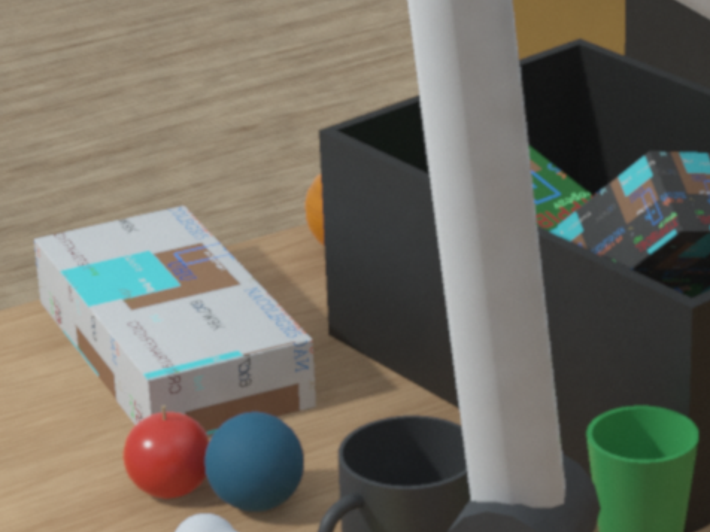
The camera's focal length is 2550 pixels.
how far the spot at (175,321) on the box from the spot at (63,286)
It's about 12 cm.
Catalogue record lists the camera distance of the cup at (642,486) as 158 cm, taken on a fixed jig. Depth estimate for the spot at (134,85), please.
430 cm.
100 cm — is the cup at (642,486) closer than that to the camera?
no
